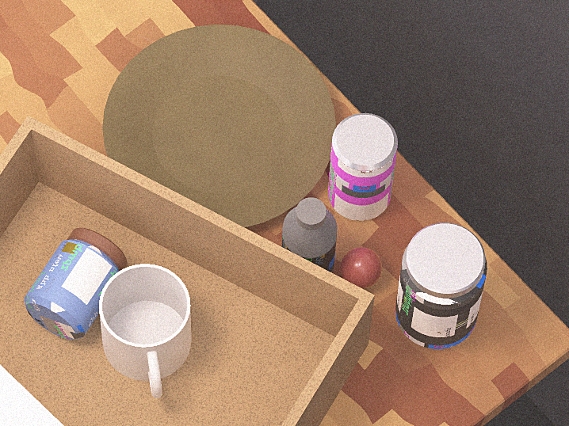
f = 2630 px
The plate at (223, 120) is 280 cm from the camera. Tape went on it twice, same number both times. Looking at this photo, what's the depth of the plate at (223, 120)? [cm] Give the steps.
Distance from the camera ≈ 280.0 cm (from the question)
No estimate is needed, so the answer is 280.0 cm.
